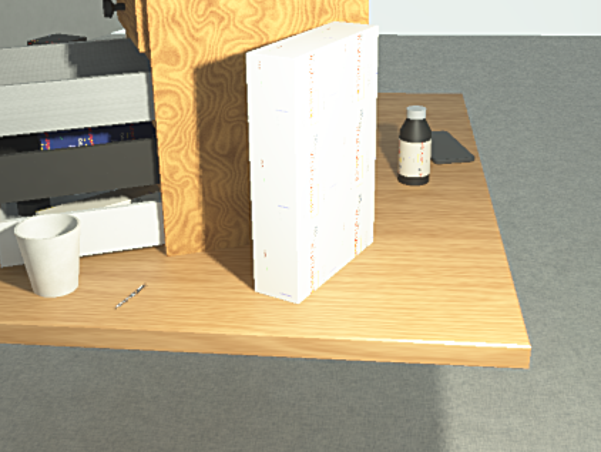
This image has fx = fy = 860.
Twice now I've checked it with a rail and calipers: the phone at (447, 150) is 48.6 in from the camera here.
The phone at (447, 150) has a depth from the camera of 48.6 in.
